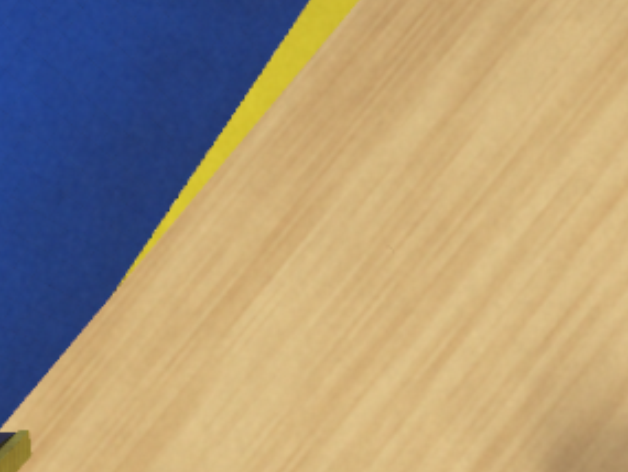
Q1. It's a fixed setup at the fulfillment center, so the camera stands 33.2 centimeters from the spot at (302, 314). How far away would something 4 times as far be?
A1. 132.8 centimeters

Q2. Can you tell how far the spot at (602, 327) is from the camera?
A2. 29.4 centimeters

